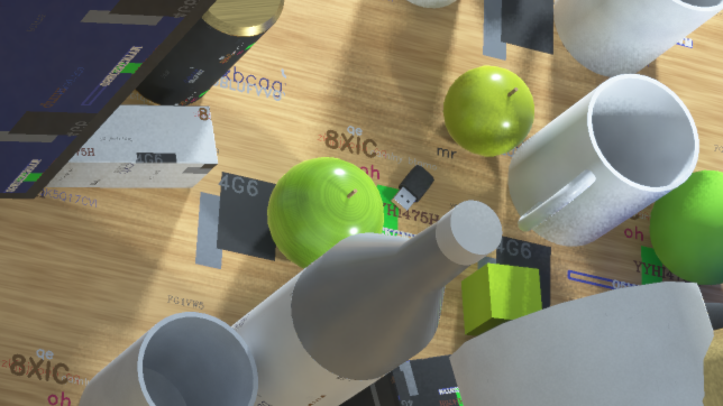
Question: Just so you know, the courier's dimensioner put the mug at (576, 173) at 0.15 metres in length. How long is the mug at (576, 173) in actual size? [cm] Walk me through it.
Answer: Physical span ~ 15.0 cm, as given
No estimate is needed, so the answer is 15.0 cm.
